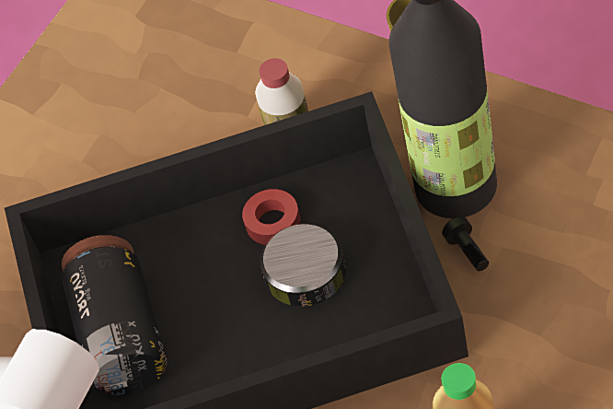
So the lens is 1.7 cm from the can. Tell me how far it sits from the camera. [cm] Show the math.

1.7 cm can't be right, so I'll go by the picture.
True size: about 8.3 cm
Edge pixels: (263, 274), (343, 255)
Size in the image = sqrt((343 - 263)^2 + (274 - 255)^2) = 82 px
Focal length: about 1700 px
Distance from the camera = focal length * true size / size in the image = 1700 * 8.3 / 82 = 172.1 cm
